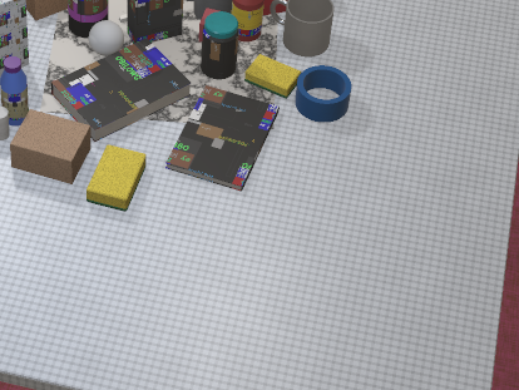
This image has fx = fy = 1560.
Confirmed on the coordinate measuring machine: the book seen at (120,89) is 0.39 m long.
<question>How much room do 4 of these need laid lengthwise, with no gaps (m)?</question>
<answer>1.56 m</answer>
